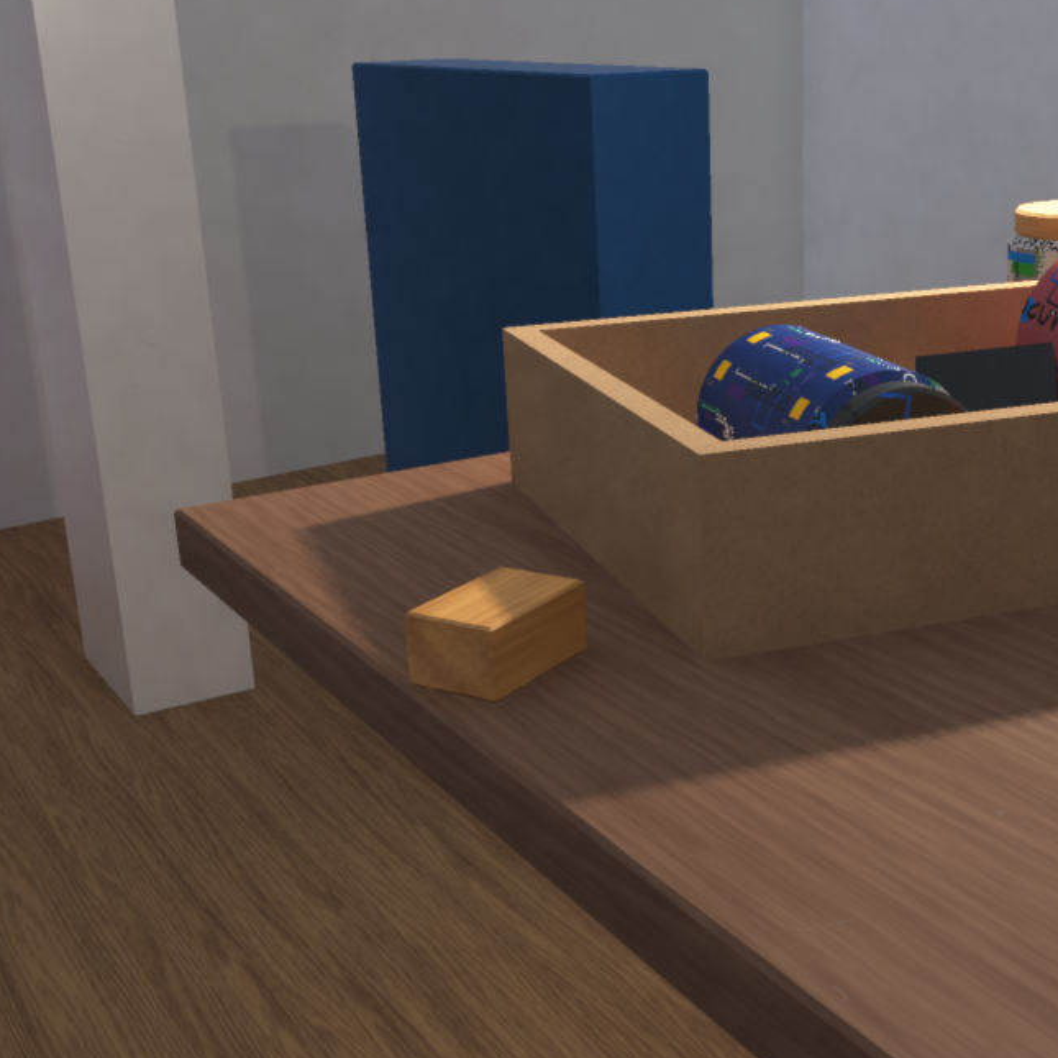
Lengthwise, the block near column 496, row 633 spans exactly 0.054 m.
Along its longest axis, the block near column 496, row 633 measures 0.054 m.
